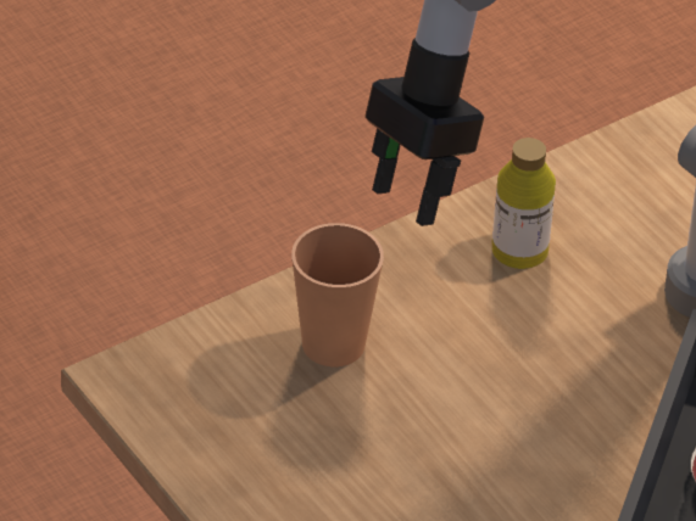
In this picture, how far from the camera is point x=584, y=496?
It's roughly 2.94 metres from the lens.

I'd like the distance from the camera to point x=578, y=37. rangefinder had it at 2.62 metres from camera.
No need to estimate: it's 2.62 metres.

